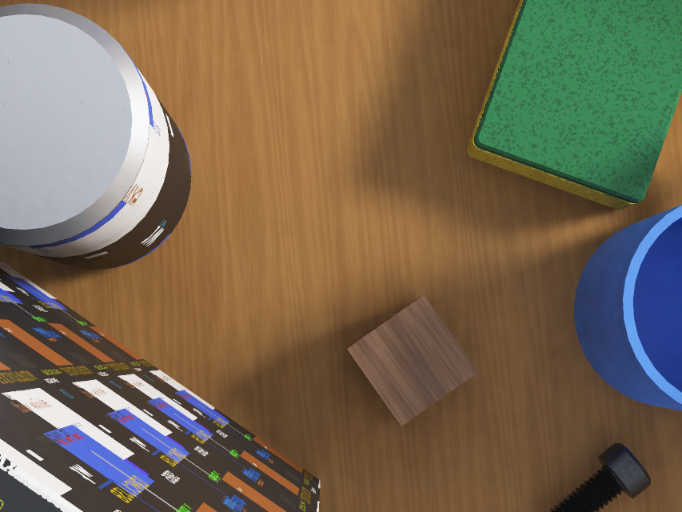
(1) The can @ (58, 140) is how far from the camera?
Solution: about 36.1 centimeters
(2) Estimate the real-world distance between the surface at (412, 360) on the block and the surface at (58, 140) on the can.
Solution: about 14.7 centimeters
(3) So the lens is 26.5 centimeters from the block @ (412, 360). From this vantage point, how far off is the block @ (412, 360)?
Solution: 26.5 centimeters
